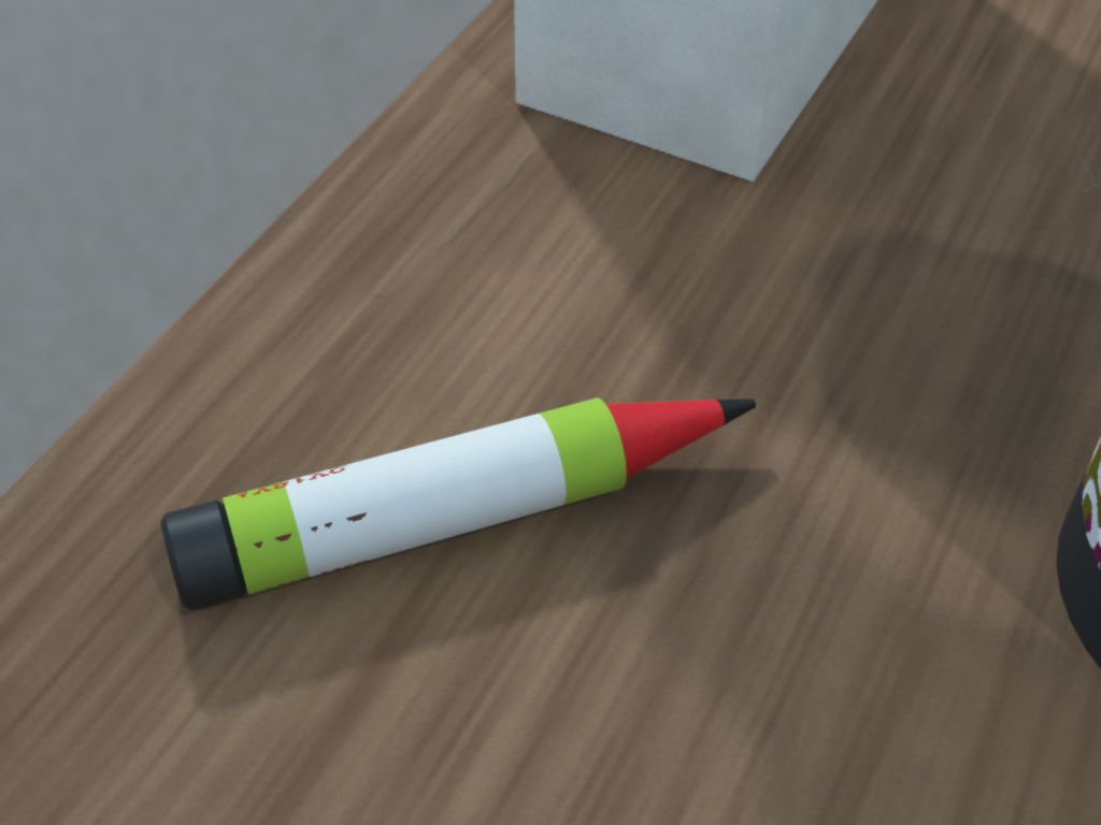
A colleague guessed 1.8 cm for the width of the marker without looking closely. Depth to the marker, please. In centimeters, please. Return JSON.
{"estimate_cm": 22.3}
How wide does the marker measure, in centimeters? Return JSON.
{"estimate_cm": 1.5}
